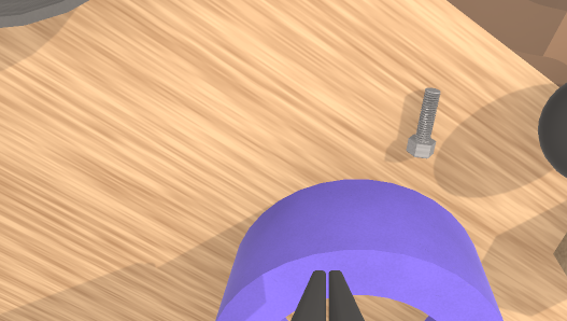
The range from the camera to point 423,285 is 0.167 metres.
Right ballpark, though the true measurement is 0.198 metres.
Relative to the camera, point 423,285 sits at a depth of 0.198 metres.
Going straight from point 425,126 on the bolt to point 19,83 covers 0.185 metres.
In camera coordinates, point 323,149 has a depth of 0.239 metres.
